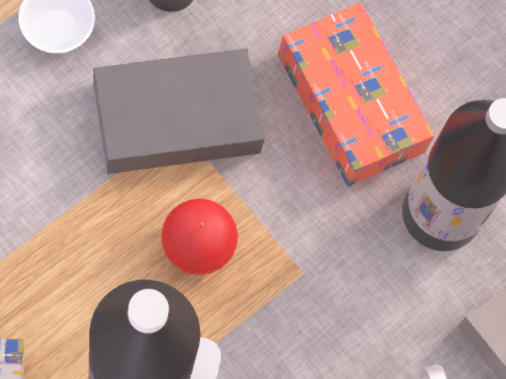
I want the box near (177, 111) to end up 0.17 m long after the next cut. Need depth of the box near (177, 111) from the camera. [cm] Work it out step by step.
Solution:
Real size: about 17.3 cm
Edge pixels: (99, 121), (256, 100)
Size in the image = sqrt((256 - 99)^2 + (121 - 100)^2) = 158 px
Focal length: about 1780 px
Depth = focal length * real size / size in the image = 1780 * 17.3 / 158 = 194.9 cm
